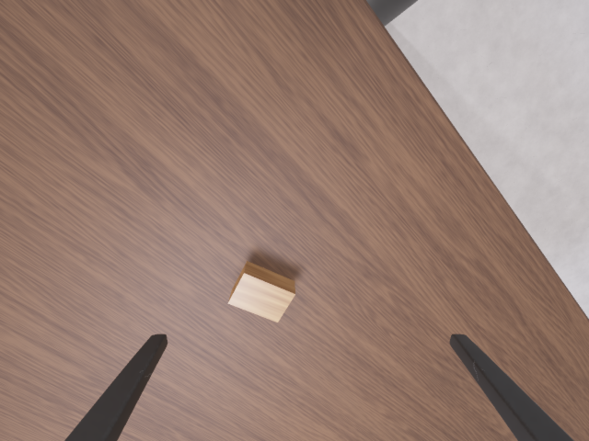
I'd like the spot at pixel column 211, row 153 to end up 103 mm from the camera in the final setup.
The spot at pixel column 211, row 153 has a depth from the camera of 199 mm.
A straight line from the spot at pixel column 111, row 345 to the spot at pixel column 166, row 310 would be 69 mm long.
